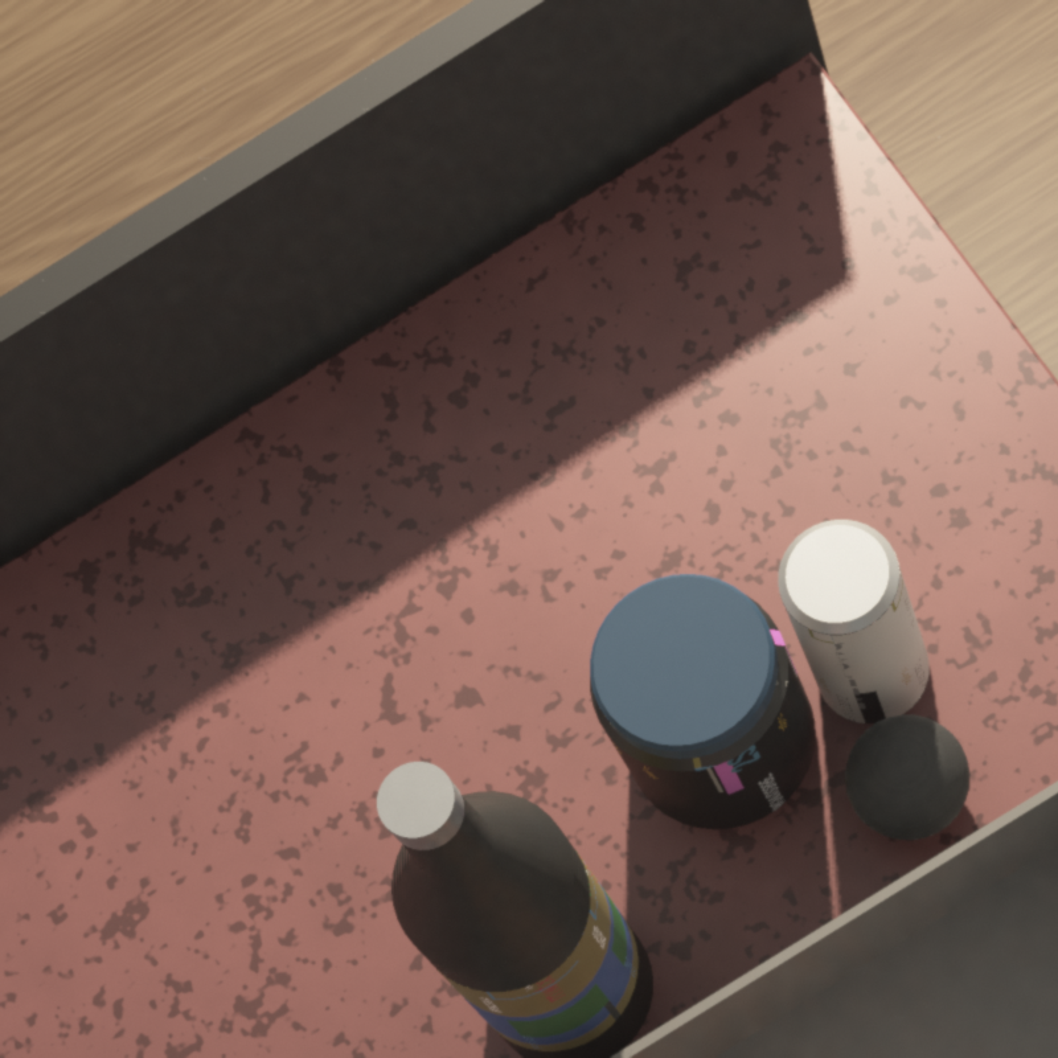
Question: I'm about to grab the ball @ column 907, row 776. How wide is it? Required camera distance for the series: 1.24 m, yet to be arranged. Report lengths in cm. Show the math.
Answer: Distance ≈ 159.4 cm
Edges: (852, 749), (963, 805)
Size in pixels = √((963 − 852)² + (805 − 749)²) = 124 px
Focal length ≈ 3560 px
Physical size = distance × size in pixels / focal length = 159.4 × 124 / 3560 = 5.6 cm
